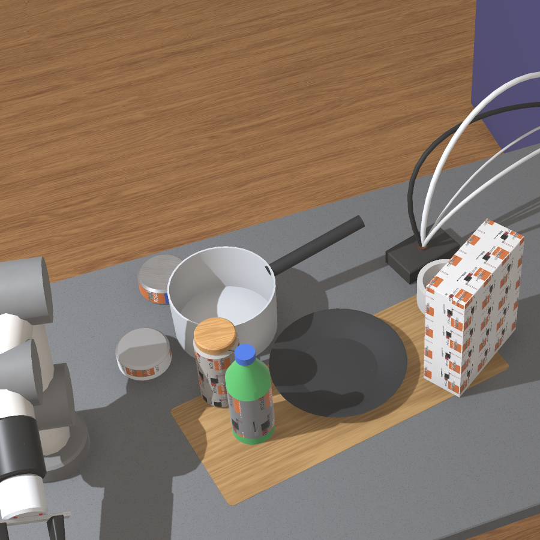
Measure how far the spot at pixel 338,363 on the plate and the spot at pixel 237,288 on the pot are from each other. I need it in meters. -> Roughly 0.23 metres.
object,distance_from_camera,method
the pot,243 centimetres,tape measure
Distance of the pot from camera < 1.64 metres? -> No.
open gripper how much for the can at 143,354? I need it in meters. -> Roughly 0.08 metres.
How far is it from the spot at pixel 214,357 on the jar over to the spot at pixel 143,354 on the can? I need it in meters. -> Roughly 0.17 metres.
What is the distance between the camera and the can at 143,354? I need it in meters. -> Roughly 2.3 metres.
